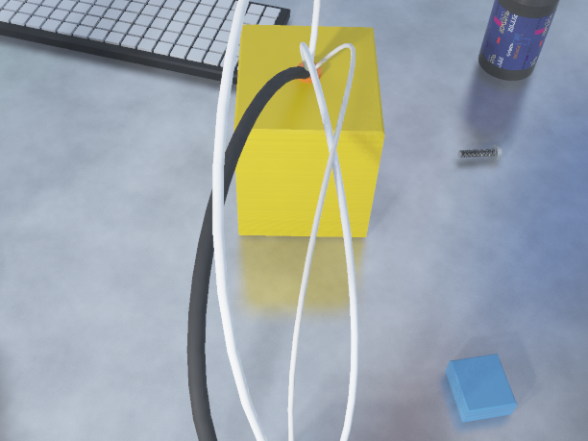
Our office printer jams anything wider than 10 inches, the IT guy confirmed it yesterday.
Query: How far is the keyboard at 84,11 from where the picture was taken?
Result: 33 inches or so.
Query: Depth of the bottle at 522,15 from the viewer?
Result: The camera is 29 inches from the bottle at 522,15.
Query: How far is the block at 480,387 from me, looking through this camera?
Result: 22 inches or so.
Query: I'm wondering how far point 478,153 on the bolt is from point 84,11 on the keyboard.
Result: Approximately 18 inches.
